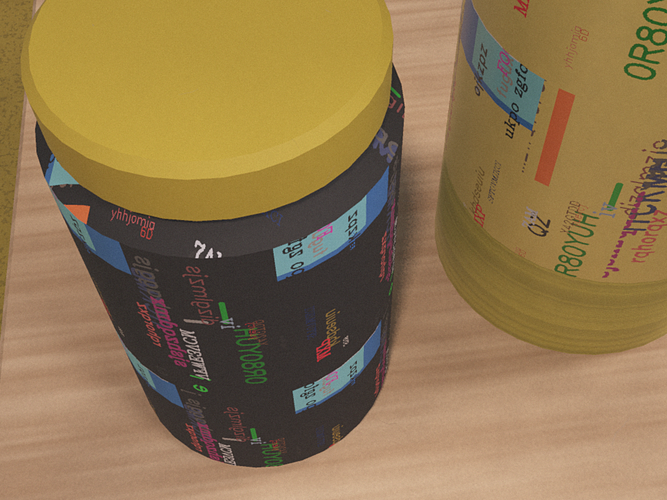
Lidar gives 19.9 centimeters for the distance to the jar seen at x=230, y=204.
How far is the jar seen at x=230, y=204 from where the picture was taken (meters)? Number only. 0.199
